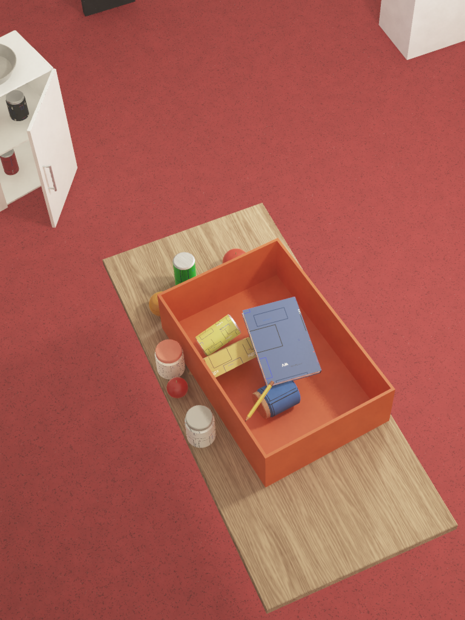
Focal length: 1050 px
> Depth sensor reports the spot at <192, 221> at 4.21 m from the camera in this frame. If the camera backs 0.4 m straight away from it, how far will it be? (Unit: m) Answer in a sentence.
Going by the figure you gave, it's 4.61 m.
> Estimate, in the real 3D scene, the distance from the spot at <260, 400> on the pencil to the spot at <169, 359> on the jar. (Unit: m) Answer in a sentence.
Going straight from the spot at <260, 400> on the pencil to the spot at <169, 359> on the jar covers 0.27 m.
